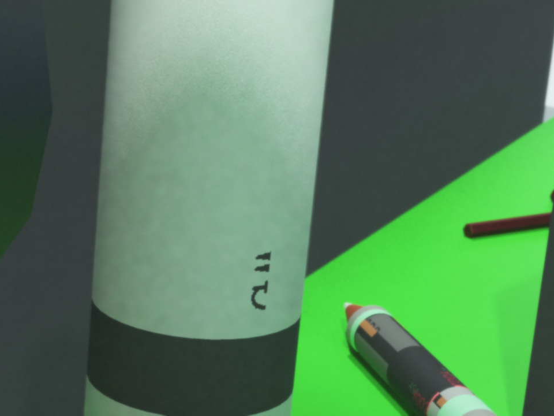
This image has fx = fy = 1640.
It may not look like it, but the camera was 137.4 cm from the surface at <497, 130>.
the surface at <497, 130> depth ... 137.4 cm
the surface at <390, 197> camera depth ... 114.2 cm
